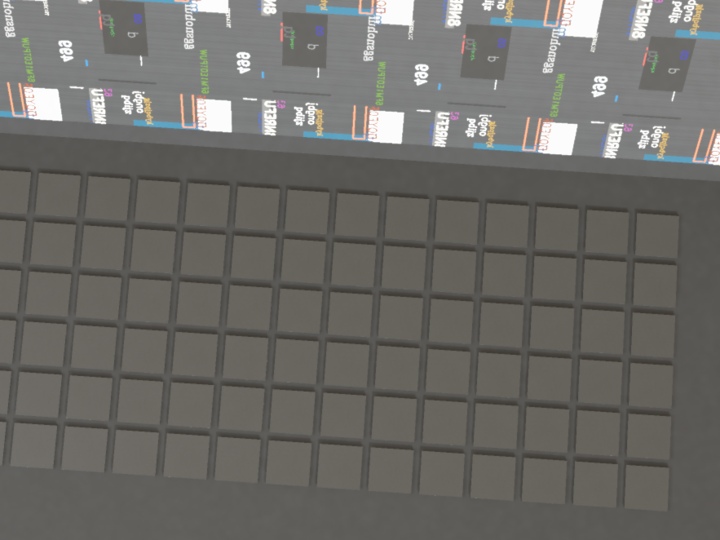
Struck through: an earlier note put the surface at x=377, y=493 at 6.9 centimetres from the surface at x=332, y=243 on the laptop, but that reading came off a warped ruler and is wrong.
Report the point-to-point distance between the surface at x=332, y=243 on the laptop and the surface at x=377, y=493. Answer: Approx. 9.5 centimetres.
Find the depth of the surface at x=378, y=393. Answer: Approx. 63.1 centimetres.
